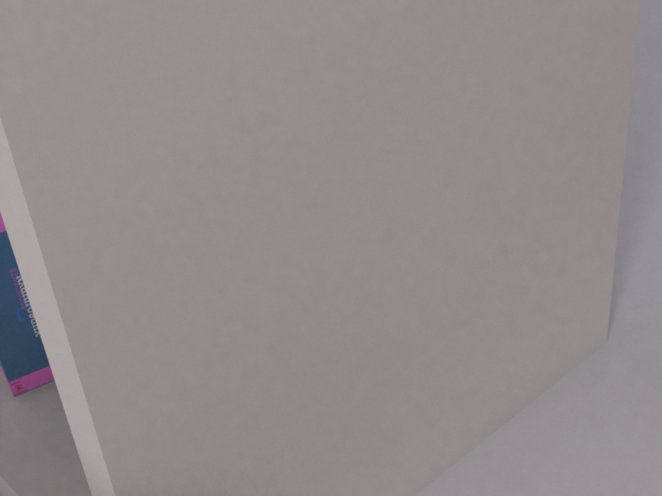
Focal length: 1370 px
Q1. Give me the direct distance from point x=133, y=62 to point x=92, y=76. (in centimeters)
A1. That's roughly 1 centimetre.

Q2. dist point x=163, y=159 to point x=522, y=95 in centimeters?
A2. Close to 12.7 centimetres.

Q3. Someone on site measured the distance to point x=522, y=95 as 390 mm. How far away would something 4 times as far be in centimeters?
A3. Going by the figure you gave, it's 156 centimetres.

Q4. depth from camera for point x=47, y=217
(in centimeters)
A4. 29 centimetres.

